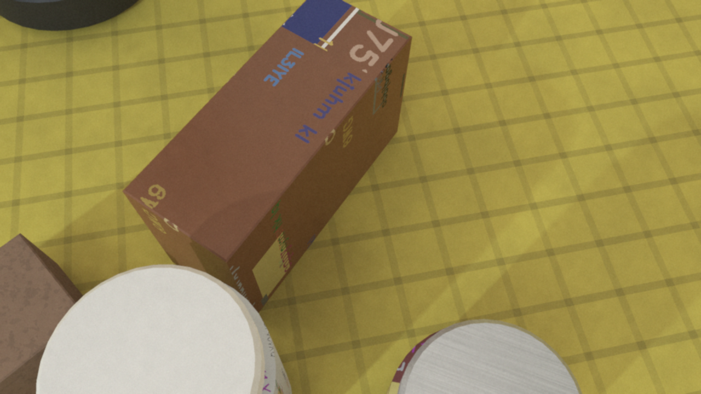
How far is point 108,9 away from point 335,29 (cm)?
20 cm.
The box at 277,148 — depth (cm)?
28 cm.
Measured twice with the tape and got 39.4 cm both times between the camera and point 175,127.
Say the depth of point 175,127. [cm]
39.4 cm.
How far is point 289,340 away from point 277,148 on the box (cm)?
11.5 cm.
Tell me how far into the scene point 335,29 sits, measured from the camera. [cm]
31.3 cm.
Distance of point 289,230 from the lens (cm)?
30.7 cm.
